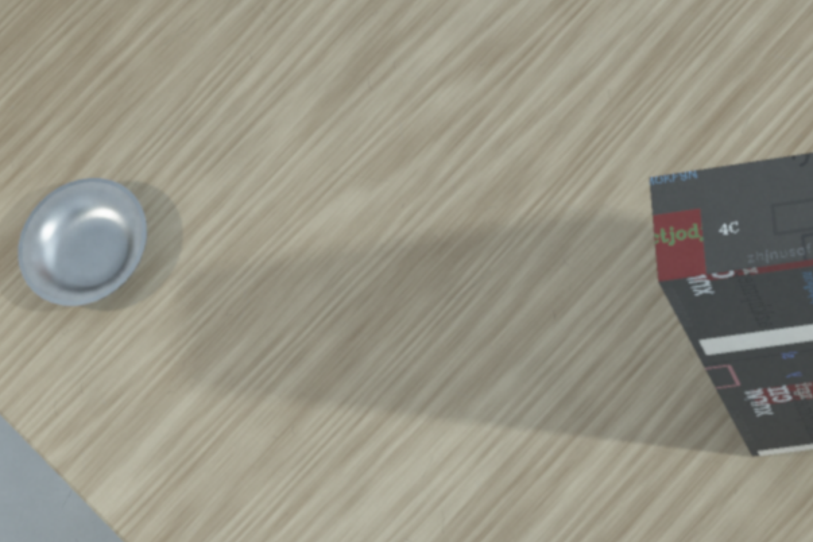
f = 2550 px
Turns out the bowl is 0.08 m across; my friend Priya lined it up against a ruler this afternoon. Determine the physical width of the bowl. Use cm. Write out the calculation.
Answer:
True size ≈ 8.0 cm (as stated)
No estimate is needed, so the answer is 8.0 cm.
